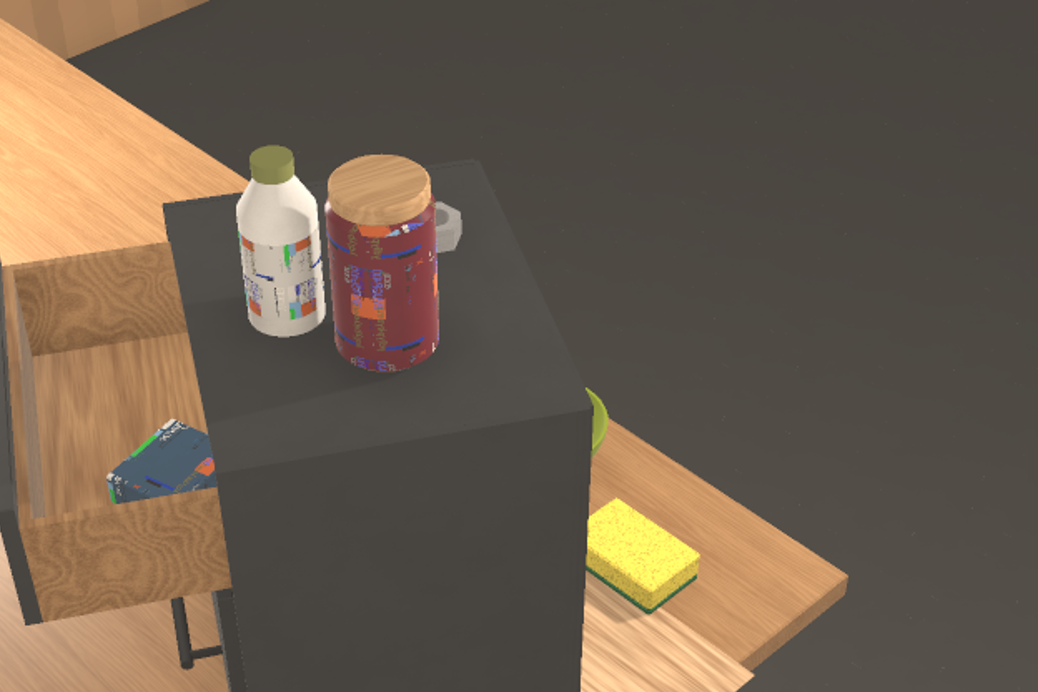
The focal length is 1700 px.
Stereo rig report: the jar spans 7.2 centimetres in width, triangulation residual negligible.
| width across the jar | 7.2 centimetres. |
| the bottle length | 13.9 centimetres. |
